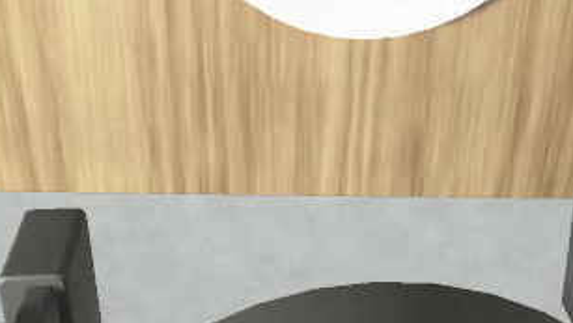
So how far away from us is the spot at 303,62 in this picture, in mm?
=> 487 millimetres from the camera.
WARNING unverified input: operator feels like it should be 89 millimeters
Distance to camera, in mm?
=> Somewhere near 487 millimetres.
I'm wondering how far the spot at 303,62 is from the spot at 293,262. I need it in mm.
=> ~988 millimetres
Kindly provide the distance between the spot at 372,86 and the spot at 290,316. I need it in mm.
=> I'd say 409 millimetres.
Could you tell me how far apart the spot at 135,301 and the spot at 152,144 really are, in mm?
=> I get 1022 millimetres.
